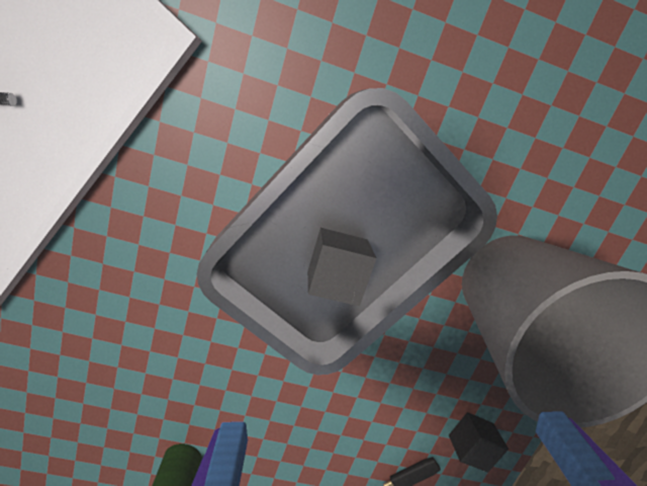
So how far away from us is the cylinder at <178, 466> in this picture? 24.4 centimeters
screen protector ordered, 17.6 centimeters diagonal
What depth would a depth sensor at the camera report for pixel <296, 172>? 17.6 centimeters
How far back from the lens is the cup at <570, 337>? 20.5 centimeters
